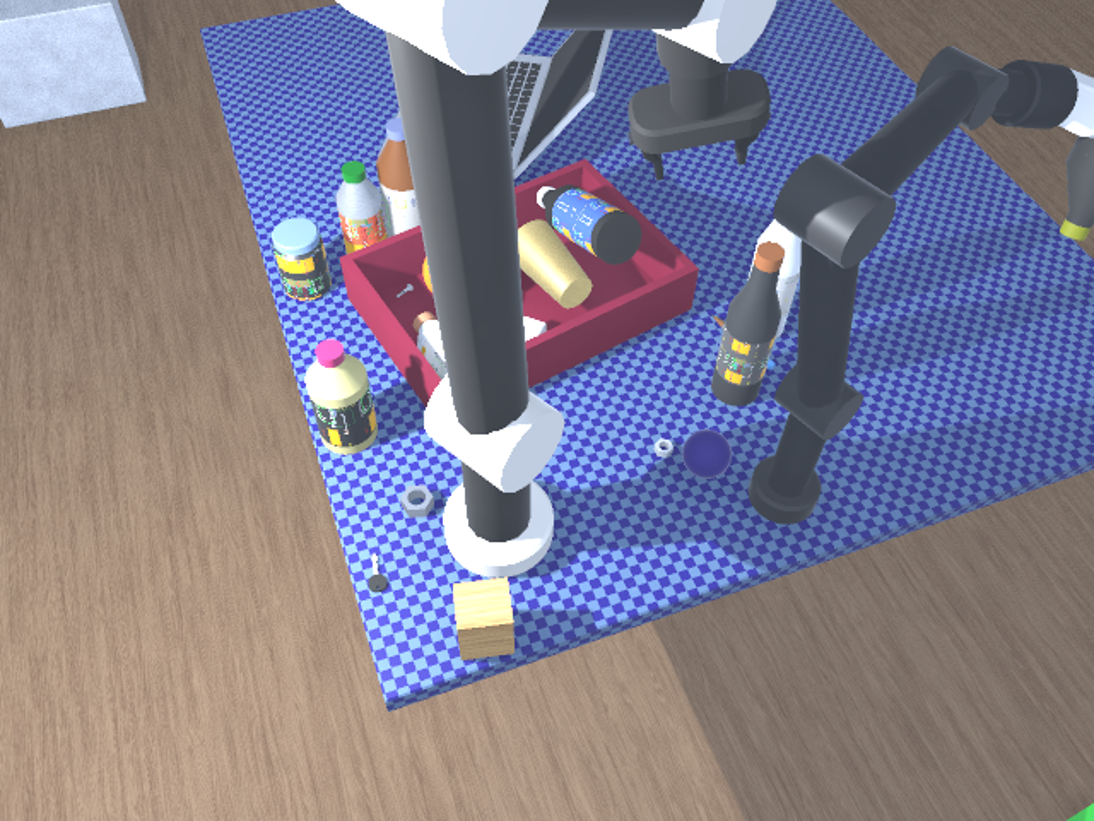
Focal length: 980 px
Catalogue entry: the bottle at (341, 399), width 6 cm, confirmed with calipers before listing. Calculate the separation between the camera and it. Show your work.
Physical size ~ 6.0 cm (from the question)
Edges: (312, 403), (370, 389)
Apparent size = sqrt((370 - 312)**2 + (403 - 389)**2) = 60 px
Depth = focal length * physical size / apparent size = 980 * 6.0 / 60 = 98.0 cm
